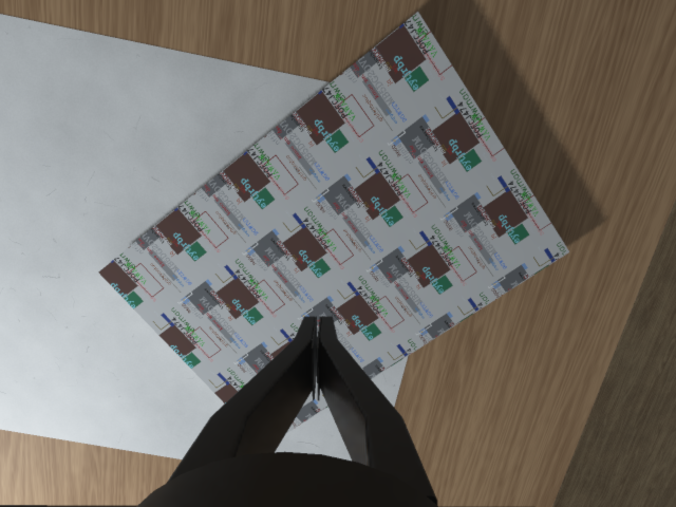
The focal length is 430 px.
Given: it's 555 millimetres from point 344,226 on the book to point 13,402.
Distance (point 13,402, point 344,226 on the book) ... 555 millimetres
